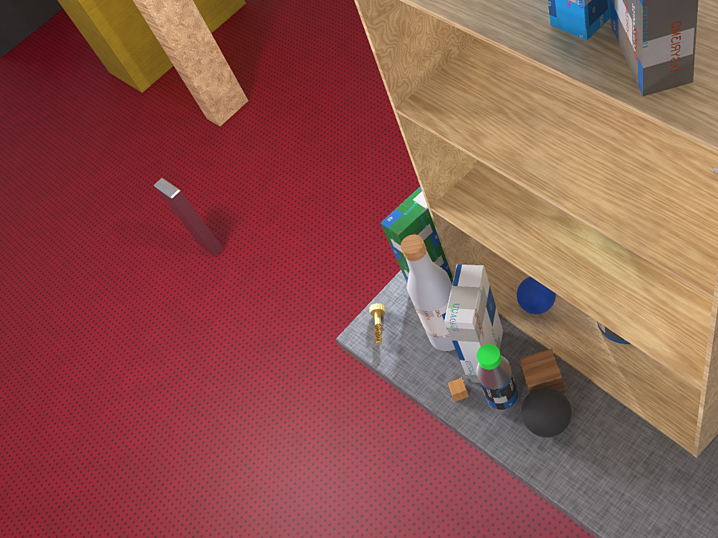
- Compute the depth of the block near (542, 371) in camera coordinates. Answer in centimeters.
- 108.6 cm
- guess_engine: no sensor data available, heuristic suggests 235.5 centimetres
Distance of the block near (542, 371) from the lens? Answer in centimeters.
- 108.6 cm
